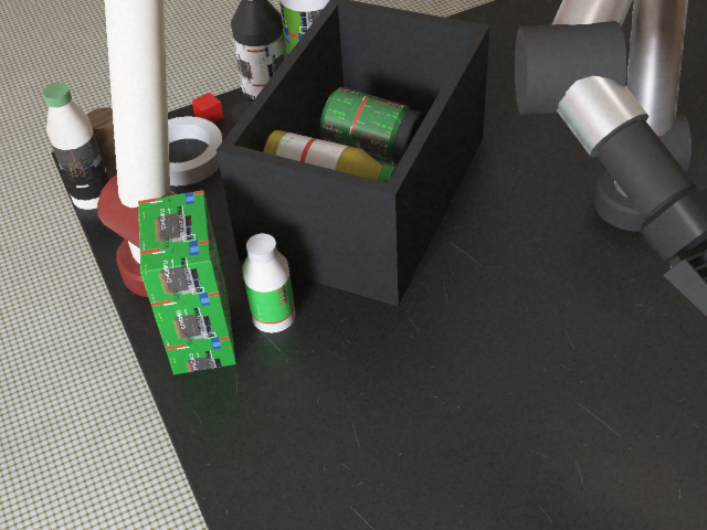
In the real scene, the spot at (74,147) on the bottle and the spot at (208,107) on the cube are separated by 21.5 cm, point to point.
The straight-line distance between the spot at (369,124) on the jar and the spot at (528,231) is 22.4 cm.
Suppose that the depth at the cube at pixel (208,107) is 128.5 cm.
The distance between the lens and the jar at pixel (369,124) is 110.8 cm.
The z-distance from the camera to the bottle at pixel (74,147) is 113.1 cm.
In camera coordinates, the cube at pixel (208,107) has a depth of 128.5 cm.
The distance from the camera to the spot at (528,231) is 113.9 cm.
